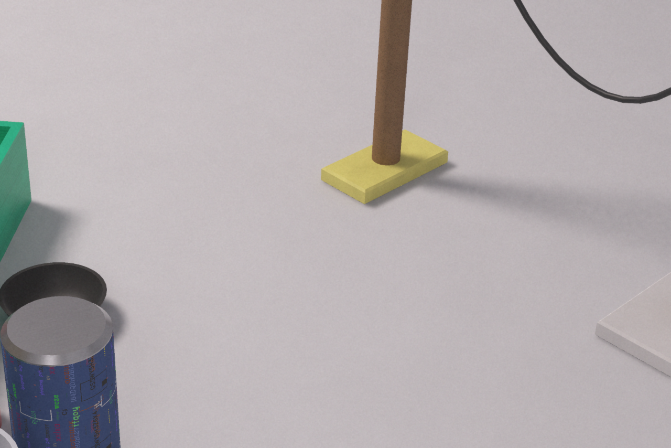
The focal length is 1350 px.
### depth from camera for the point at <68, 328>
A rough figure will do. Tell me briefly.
Maybe 32 in.

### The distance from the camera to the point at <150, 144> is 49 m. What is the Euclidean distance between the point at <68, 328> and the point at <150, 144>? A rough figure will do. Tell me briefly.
Roughly 18 in.

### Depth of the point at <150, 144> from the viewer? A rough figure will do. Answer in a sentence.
It looks closer to 49 in, so I'd double-check that 49 m.

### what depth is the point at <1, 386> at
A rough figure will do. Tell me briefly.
37 in or so.

